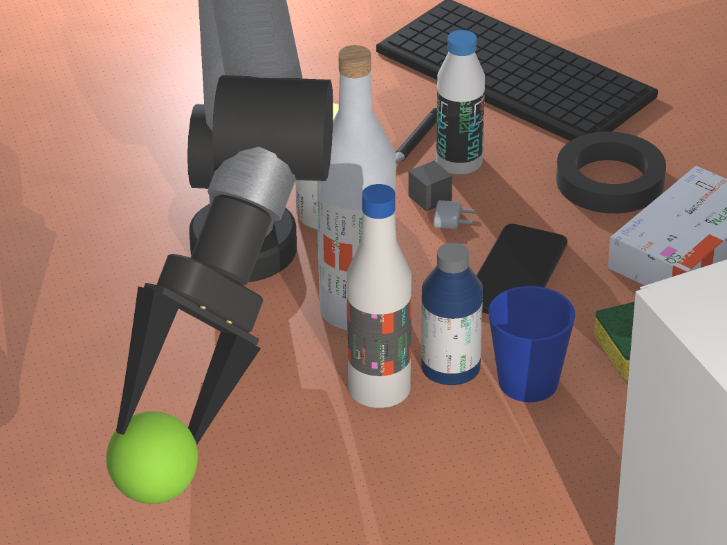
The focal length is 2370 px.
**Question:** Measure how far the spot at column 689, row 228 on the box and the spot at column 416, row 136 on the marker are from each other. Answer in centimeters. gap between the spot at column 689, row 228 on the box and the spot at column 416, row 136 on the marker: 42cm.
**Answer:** 42 centimeters.

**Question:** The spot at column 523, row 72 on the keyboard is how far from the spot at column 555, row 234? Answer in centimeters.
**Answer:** Roughly 35 centimeters.

